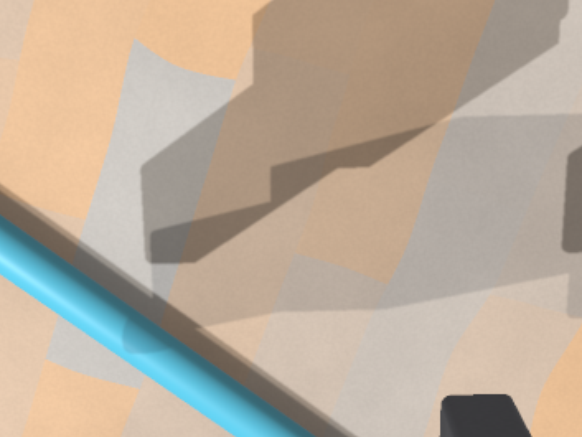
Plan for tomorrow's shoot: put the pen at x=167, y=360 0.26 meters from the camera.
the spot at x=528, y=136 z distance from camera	0.2 meters
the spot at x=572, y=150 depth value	0.202 meters
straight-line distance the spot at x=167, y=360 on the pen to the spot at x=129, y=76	0.059 meters
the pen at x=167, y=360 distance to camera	0.202 meters
